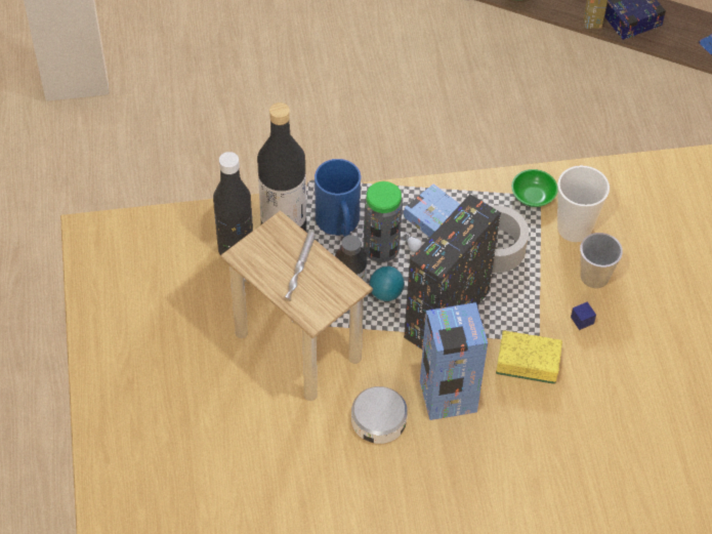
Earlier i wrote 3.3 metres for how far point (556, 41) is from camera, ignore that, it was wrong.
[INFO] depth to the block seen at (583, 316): 2.49 metres
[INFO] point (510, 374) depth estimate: 2.45 metres
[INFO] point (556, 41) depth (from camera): 4.15 metres
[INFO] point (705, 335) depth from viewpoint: 2.51 metres
